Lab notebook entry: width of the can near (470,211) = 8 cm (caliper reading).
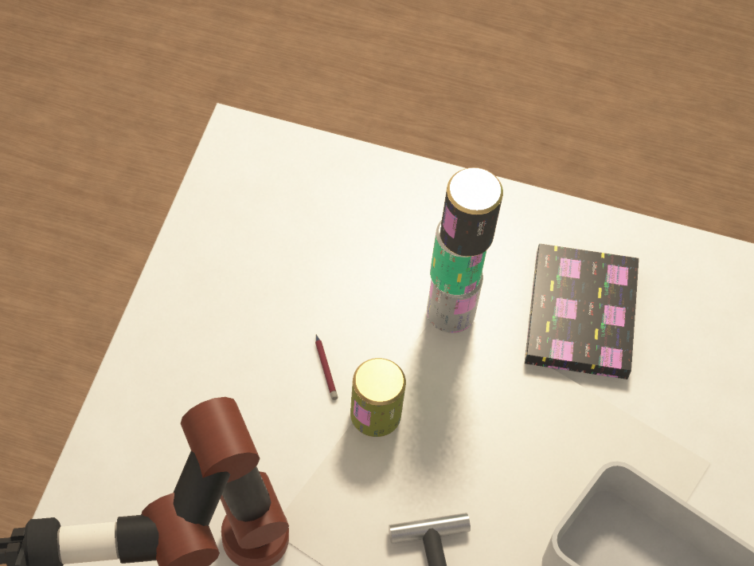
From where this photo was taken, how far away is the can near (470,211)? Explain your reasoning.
Physical size = 8.0 cm (your figure)
Opposite edges: (443, 206), (498, 218)
Apparent size = √((498 − 443)² + (218 − 206)²) = 56 px
Focal length ≈ 1420 px
Distance from the camera = focal length × physical size ÷ apparent size = 1420 × 8.0 ÷ 56 = 202.9 cm
